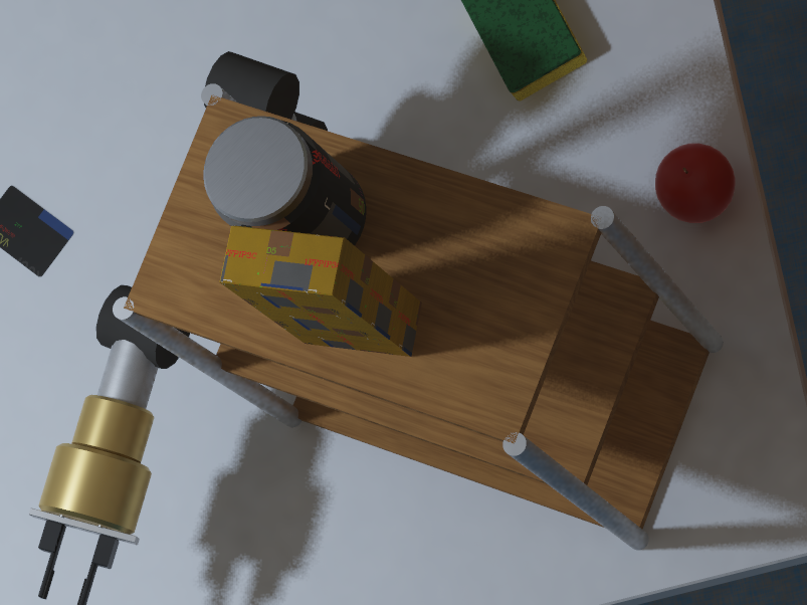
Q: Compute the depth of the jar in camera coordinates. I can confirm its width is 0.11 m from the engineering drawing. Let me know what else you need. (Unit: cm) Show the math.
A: Real span = 11.0 cm (as stated)
Opposite edges: (279, 230), (295, 125)
Span in the image = sqrt((295 - 279)^2 + (230 - 125)^2) = 106 px
Focal length ≈ 3050 px
Depth = focal length * real span / span in the image = 3050 * 11.0 / 106 = 316.5 cm
